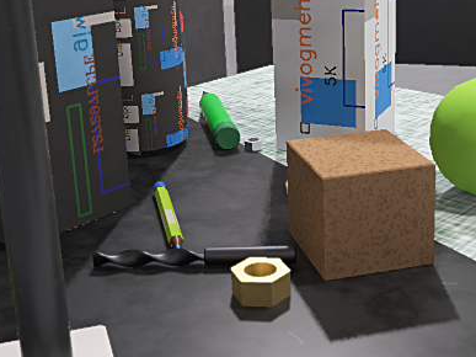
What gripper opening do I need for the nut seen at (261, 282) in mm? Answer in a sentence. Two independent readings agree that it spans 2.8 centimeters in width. The width across the nut seen at (261, 282) works out to 28 mm.
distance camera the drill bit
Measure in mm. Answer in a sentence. The drill bit has a depth from the camera of 453 mm.
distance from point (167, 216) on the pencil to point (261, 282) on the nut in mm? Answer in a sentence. The segment joining point (167, 216) on the pencil and point (261, 282) on the nut has a length of 112 mm.
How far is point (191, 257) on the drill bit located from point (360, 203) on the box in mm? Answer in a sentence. Point (191, 257) on the drill bit and point (360, 203) on the box are 96 mm apart.
